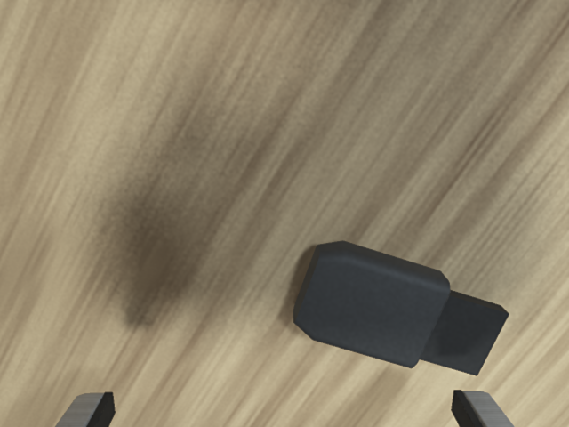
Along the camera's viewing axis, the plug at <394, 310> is 114 mm out.
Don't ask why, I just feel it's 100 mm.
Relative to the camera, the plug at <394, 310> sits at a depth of 114 mm.
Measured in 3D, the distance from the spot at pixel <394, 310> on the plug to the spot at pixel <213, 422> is 66 mm.
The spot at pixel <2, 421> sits 137 mm from the camera.
